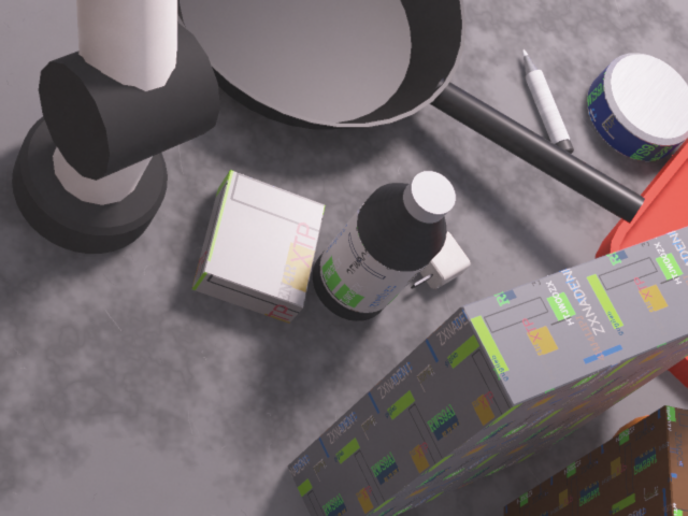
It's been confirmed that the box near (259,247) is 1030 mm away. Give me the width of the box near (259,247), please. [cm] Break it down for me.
Depth ≈ 103.0 cm (given)
Edge pixels: (208, 229), (312, 264)
Apparent span = √((312 - 208)² + (264 - 229)²) = 110 px
Focal length ≈ 1500 px
True span = depth × apparent span / focal length = 103.0 × 110 / 1500 = 7.6 cm
